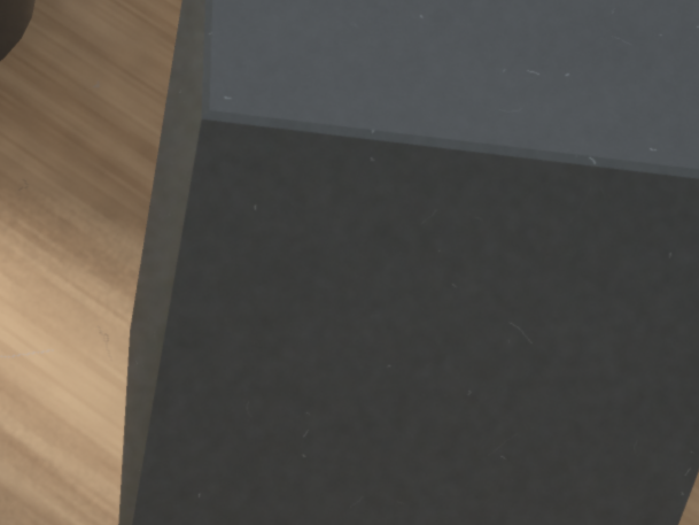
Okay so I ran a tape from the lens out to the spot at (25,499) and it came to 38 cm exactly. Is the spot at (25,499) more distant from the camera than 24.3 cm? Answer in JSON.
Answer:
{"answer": true}
